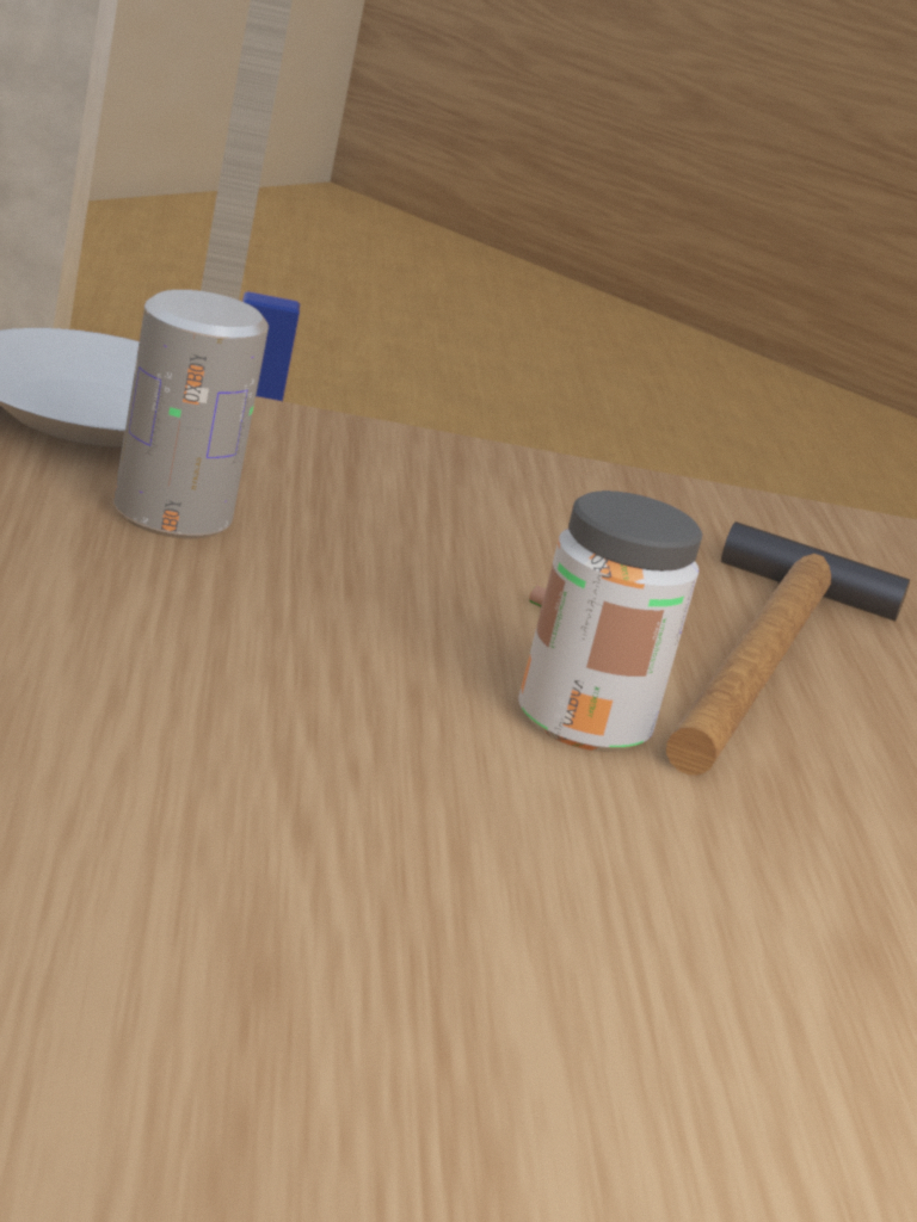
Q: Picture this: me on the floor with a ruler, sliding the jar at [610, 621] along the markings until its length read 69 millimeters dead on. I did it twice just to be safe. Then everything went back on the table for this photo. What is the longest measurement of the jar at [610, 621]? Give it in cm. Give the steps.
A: True size ≈ 6.9 cm (from the question)
There's nothing to calculate: the length is 6.9 cm.
